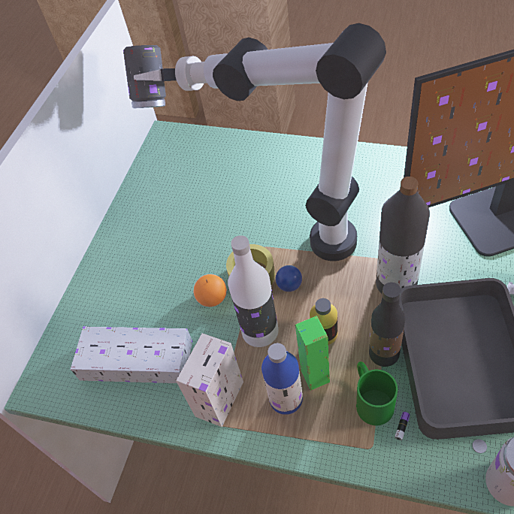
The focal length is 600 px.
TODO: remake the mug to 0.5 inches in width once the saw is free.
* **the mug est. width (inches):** 3.1
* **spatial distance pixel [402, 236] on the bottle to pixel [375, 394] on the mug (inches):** 12
